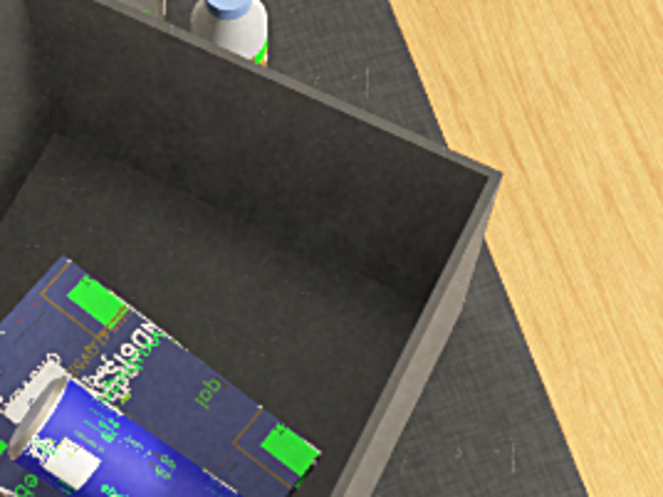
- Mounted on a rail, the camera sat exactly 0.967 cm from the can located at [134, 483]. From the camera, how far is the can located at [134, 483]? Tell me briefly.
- I think there's been a mix-up: it looks like 0.967 m, not 0.967 cm.
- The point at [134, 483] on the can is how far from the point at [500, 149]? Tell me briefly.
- Just about 1.226 m.
